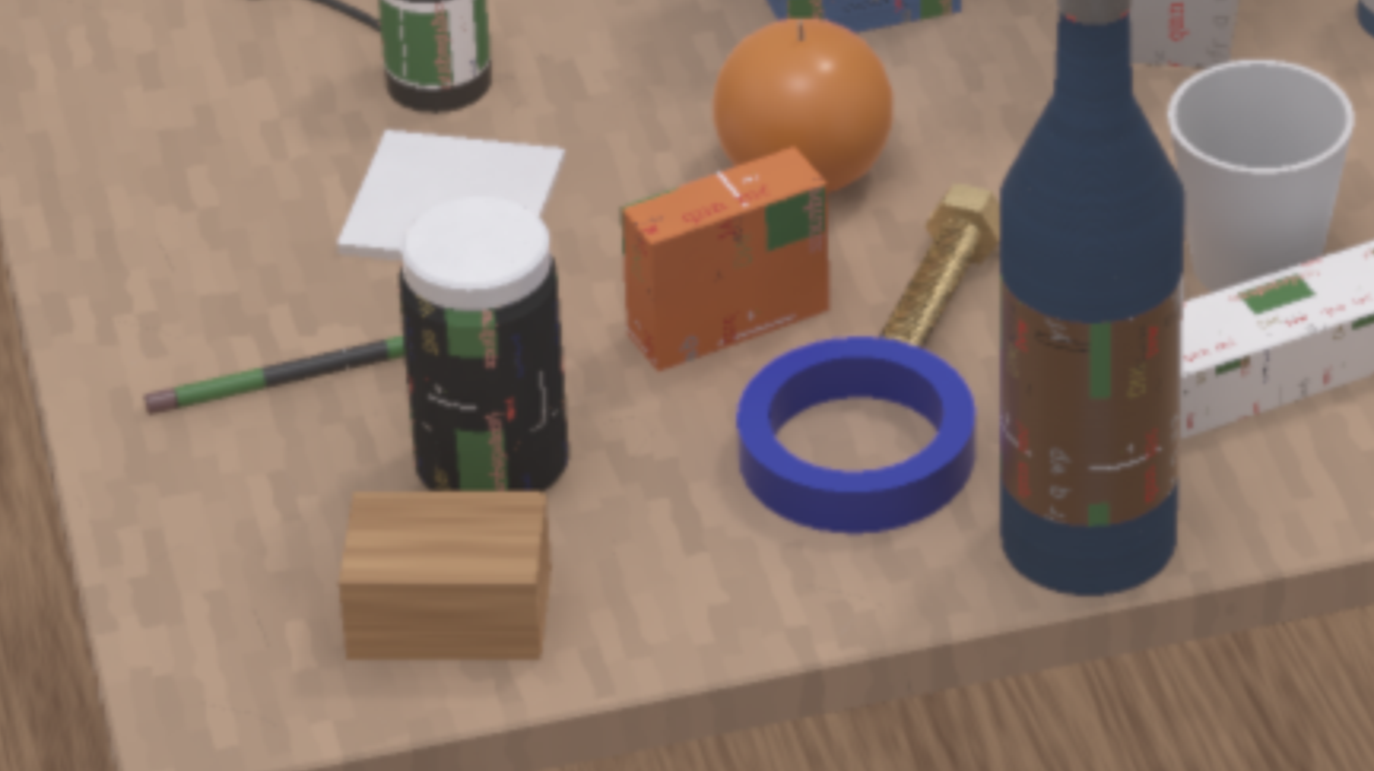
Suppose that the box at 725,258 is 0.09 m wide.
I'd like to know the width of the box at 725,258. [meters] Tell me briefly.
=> 0.09 m
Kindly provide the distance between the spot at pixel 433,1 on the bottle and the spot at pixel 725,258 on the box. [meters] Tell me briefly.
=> Straight line: 0.21 m.
